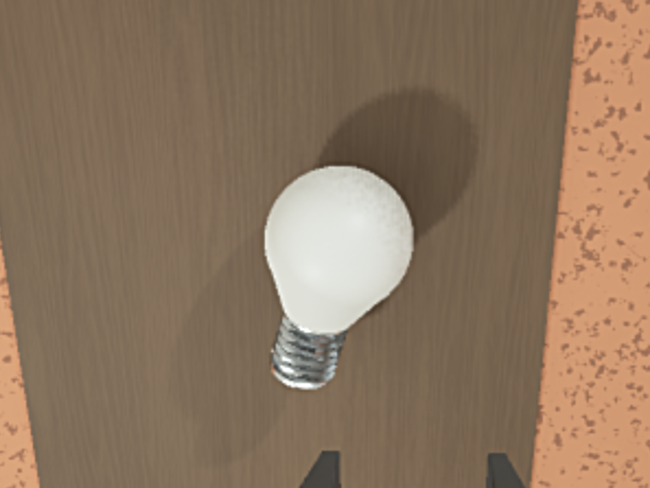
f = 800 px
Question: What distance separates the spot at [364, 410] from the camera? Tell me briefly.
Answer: It's about 352 mm away.

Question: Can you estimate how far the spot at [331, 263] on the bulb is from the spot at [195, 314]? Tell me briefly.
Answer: Around 100 mm, point to point.

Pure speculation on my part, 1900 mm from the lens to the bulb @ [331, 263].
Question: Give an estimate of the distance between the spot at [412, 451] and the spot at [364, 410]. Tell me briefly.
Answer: roughly 29 mm

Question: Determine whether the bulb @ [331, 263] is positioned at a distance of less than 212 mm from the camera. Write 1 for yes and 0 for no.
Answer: 0

